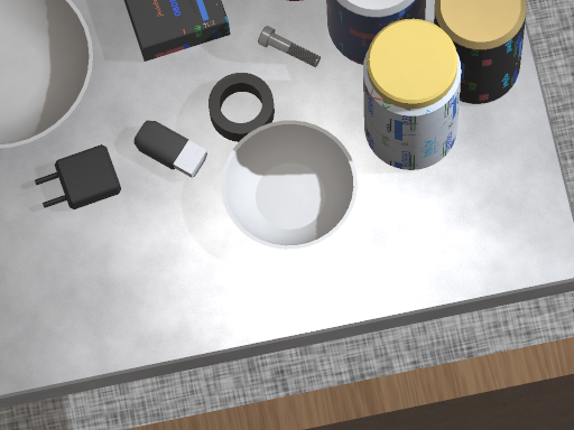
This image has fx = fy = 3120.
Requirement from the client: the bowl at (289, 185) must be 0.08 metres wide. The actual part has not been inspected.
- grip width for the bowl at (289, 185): 0.1 metres
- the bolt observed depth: 2.35 metres
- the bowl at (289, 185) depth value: 2.32 metres
